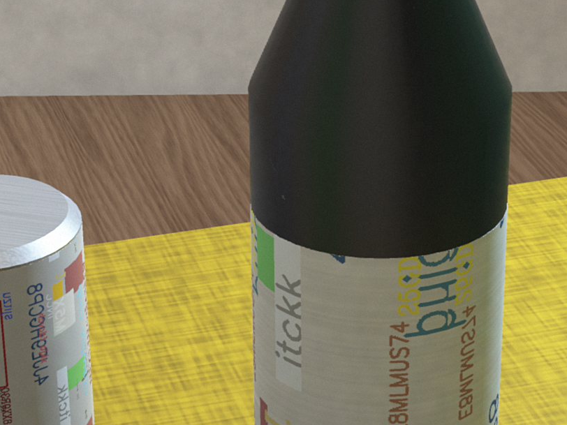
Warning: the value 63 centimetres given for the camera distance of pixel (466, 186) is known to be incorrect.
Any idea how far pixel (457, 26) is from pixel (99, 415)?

28 centimetres.

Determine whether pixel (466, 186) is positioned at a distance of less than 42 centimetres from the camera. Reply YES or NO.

NO.

